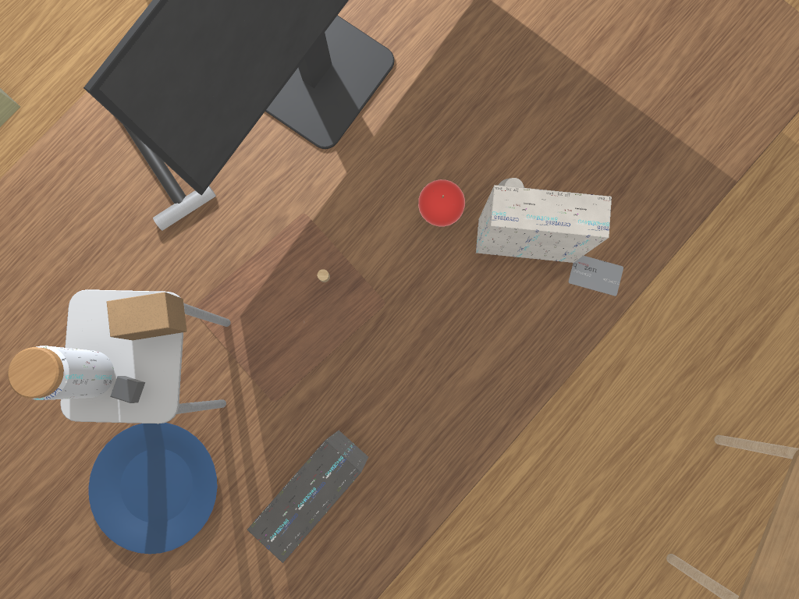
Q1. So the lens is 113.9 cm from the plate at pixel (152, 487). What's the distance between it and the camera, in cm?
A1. 113.9

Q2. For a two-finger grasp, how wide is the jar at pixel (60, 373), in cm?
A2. 5.8

